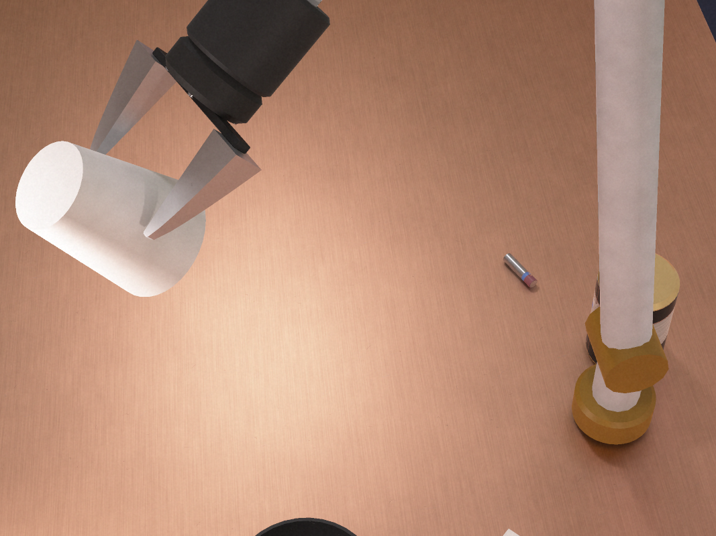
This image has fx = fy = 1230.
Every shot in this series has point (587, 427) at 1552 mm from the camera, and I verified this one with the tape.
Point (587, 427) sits 1552 mm from the camera.
